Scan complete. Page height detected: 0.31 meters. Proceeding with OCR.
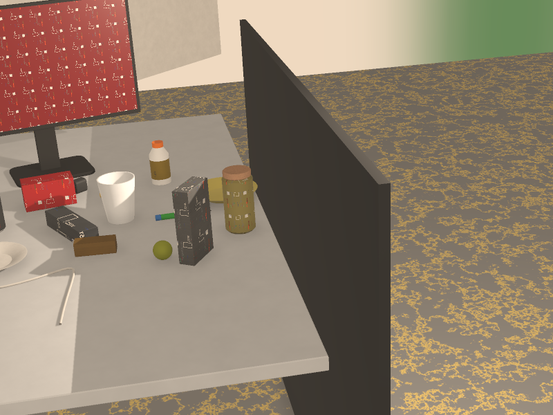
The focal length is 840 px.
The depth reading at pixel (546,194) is 4.11 meters.
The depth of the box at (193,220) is 1.77 meters.
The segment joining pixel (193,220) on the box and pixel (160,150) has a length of 0.52 meters.
